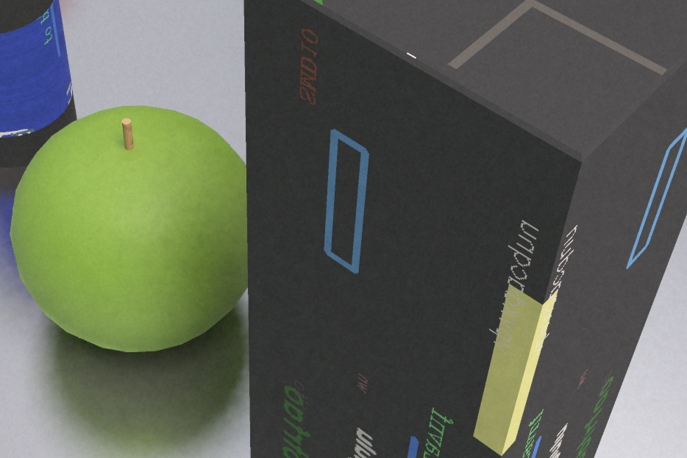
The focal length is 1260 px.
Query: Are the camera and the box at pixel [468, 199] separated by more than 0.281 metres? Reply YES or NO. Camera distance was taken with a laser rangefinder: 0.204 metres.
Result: NO
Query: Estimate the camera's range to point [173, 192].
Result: 0.332 metres
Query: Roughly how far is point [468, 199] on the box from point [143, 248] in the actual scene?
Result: 0.144 metres
